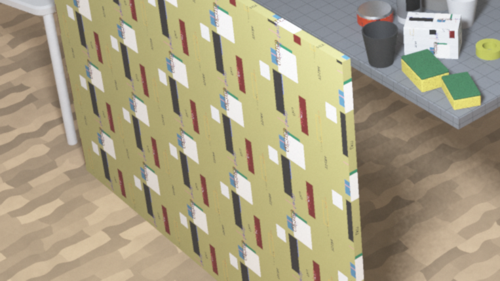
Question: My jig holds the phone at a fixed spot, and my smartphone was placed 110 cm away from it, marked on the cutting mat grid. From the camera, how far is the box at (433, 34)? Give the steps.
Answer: Physical size ≈ 12.7 cm
Edge pixels: (403, 34), (461, 36)
Apparent size = √((461 - 403)² + (36 - 34)²) = 58 px
Focal length ≈ 1370 px
Depth = focal length × physical size / apparent size = 1370 × 12.7 / 58 = 300.0 cm
